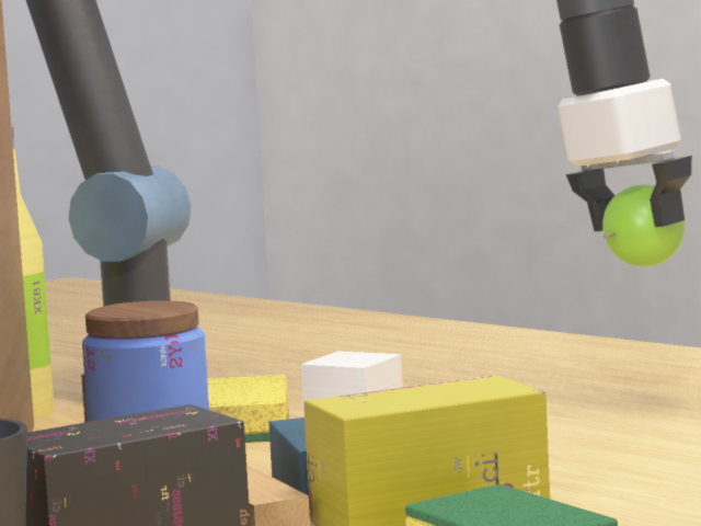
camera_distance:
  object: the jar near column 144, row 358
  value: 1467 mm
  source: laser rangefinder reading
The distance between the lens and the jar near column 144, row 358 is 1467 mm.
